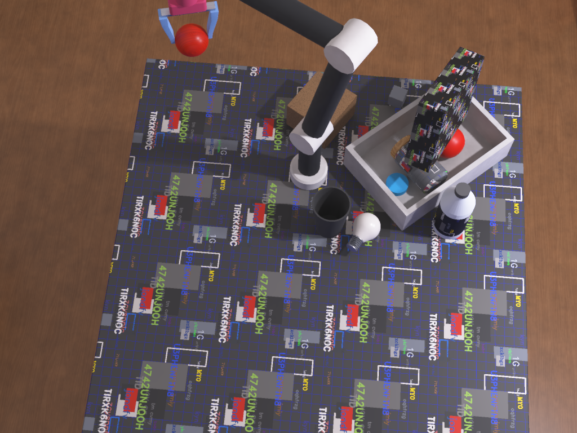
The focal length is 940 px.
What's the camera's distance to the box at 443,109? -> 5.9 ft.
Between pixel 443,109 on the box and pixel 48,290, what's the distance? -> 4.9 ft.
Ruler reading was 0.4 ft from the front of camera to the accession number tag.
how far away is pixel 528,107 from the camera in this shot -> 10.2 ft.
